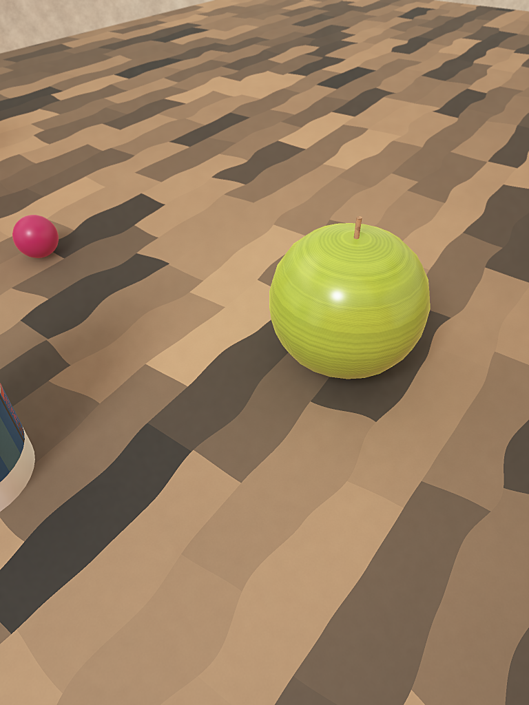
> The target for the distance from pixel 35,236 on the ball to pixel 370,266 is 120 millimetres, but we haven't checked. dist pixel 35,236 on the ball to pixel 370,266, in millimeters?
Approximately 229 millimetres.
